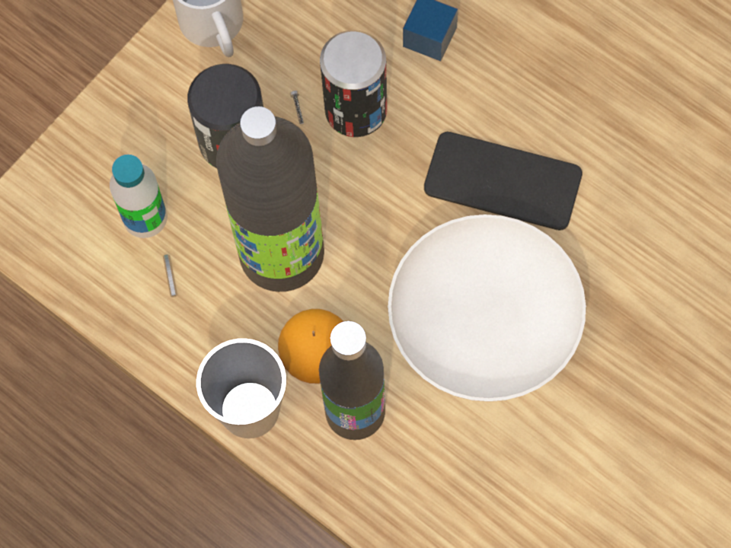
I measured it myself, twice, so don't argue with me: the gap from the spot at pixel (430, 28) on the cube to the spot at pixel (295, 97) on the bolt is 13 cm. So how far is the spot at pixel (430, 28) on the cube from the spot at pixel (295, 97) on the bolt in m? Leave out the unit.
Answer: 0.13
